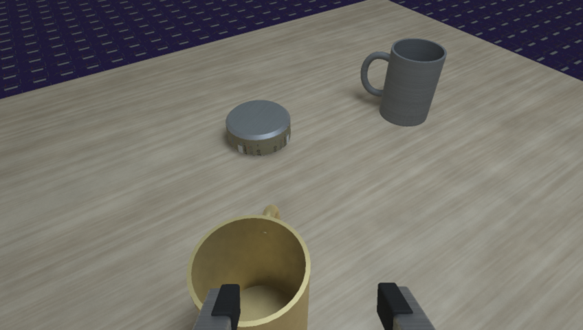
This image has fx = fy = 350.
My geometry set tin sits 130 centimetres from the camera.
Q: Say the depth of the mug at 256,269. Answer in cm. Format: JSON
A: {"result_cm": 30.2}
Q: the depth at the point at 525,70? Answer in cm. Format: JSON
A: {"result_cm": 60.4}
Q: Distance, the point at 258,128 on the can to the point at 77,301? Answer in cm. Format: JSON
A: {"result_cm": 26}
